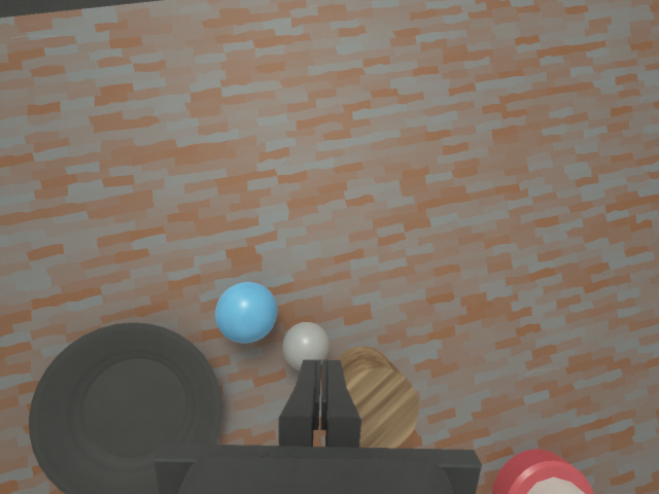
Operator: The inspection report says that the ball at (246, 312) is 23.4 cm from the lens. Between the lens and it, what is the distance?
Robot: Seen from the camera, the ball at (246, 312) lies at a depth of 23.4 cm.
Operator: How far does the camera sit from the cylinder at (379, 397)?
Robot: The camera depth at the cylinder at (379, 397) is 23 cm.
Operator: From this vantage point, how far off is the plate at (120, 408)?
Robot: Measured from the camera, the plate at (120, 408) is 26.3 cm away.
